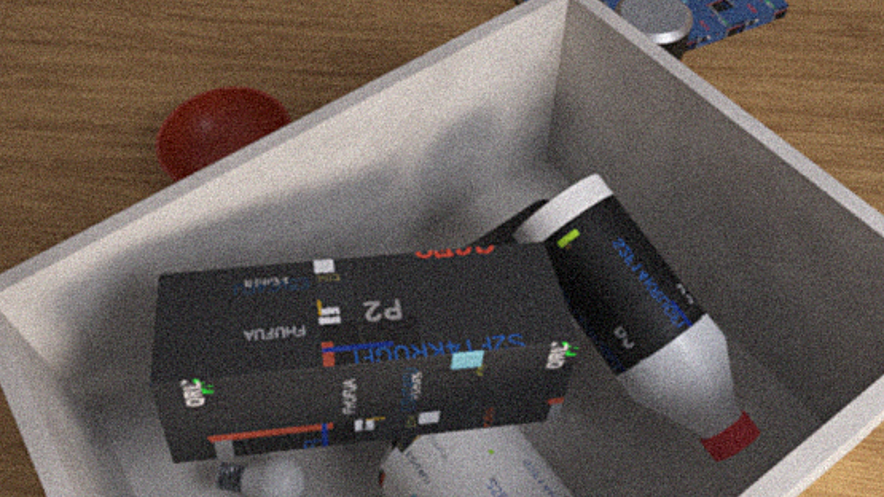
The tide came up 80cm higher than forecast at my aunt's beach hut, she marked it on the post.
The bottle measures 6cm across.
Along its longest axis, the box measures 20.3cm.
